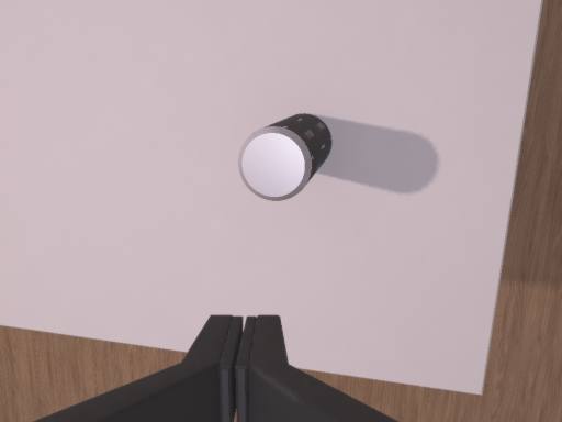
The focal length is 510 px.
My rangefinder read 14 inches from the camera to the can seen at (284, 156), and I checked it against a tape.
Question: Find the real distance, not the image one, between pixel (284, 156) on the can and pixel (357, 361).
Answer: It comes to 10.7 inches.

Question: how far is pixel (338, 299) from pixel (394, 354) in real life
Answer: I get 3.1 inches.

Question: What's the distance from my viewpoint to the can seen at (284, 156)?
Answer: That's 14 inches.

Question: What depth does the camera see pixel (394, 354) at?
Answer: It's 20.5 inches away.

